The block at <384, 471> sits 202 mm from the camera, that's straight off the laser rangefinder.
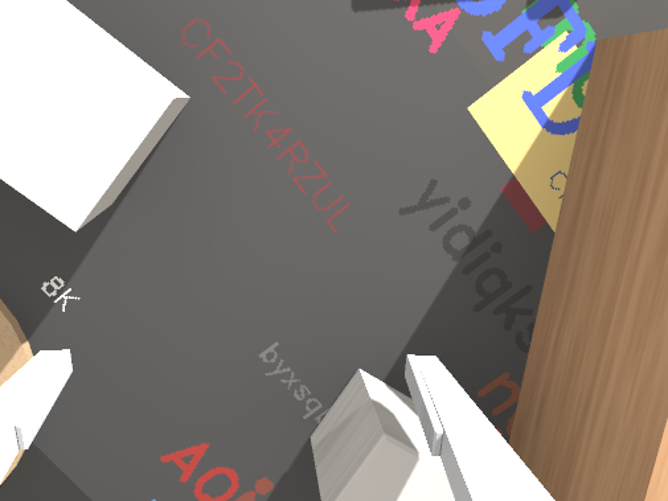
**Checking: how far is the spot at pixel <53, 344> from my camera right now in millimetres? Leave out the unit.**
227

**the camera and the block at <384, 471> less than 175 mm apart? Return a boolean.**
false

